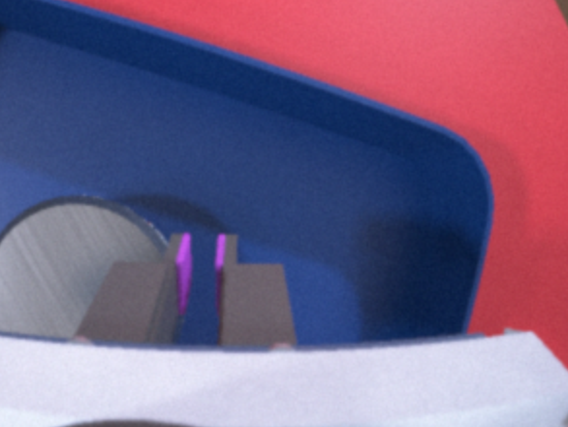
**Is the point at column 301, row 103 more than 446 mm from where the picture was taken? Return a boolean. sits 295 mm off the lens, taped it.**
False

